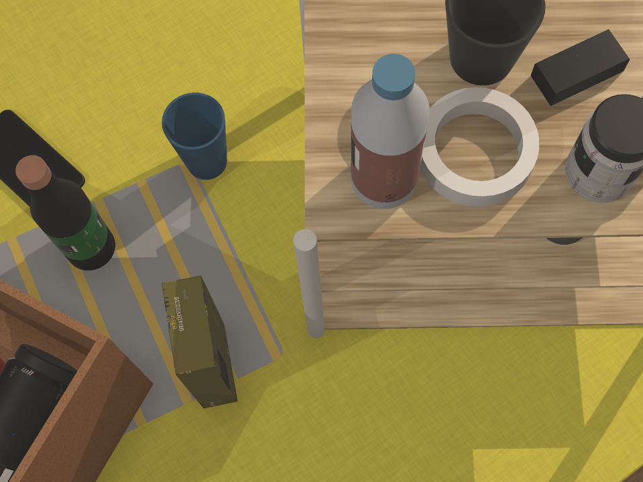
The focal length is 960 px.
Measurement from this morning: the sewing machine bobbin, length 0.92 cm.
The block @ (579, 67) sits 85 cm from the camera.
